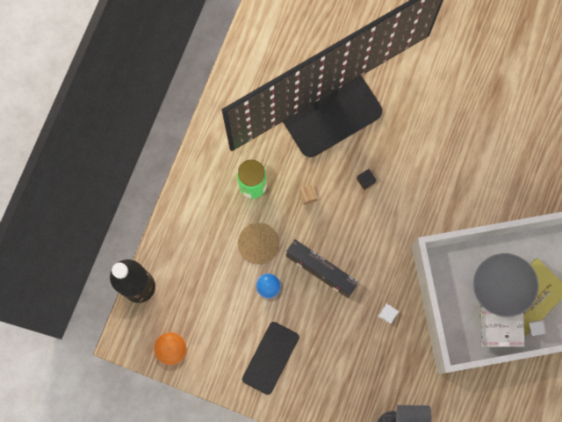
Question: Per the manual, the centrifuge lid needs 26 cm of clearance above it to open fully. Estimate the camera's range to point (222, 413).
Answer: 326 cm

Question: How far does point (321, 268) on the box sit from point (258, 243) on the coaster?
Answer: 18 cm

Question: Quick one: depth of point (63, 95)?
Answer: 242 cm

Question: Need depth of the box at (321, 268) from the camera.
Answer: 237 cm

